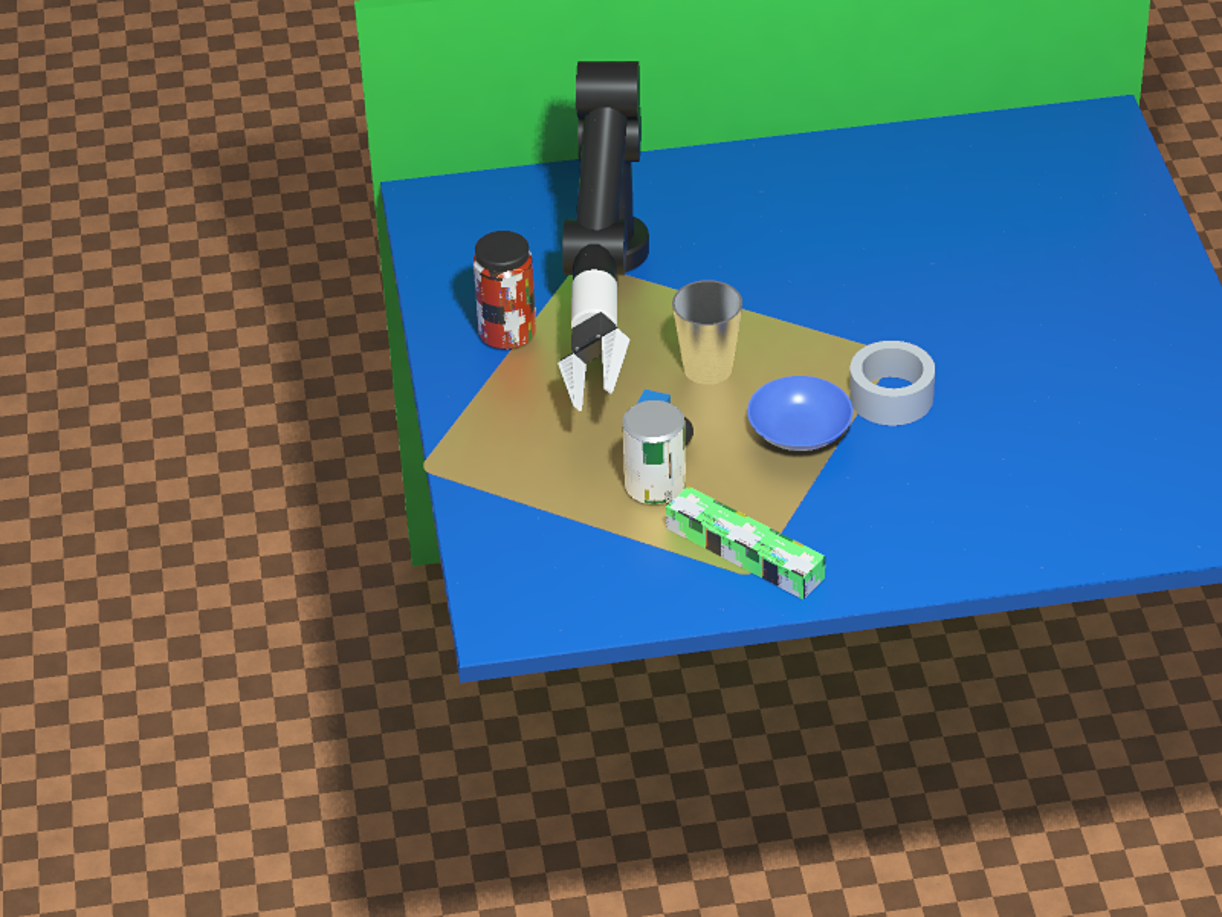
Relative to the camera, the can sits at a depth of 3.75 metres.
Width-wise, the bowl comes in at 0.13 metres.
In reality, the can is 0.07 metres wide.
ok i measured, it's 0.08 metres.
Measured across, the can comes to 0.08 metres.
